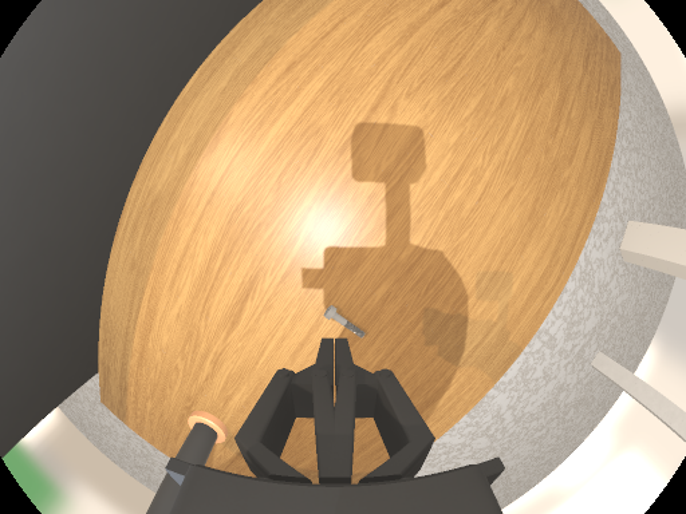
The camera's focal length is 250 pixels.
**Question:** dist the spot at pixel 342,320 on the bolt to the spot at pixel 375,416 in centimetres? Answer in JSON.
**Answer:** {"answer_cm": 23.9}

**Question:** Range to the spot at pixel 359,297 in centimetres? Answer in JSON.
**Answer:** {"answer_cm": 33.7}

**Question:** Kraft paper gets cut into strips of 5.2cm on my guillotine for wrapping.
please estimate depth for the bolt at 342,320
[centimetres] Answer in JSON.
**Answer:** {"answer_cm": 32.8}

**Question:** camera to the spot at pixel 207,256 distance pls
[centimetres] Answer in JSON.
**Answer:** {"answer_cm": 32.3}

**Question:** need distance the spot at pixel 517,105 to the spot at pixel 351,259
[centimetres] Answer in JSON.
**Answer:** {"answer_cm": 38.3}

